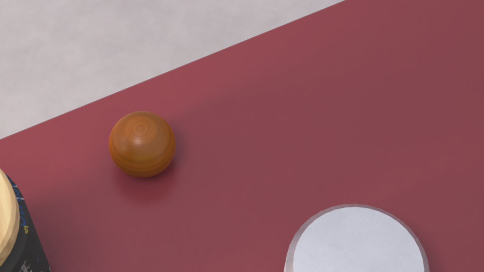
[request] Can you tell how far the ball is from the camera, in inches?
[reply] 24.5
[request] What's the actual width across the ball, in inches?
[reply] 1.6
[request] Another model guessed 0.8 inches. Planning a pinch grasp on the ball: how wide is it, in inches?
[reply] 1.6
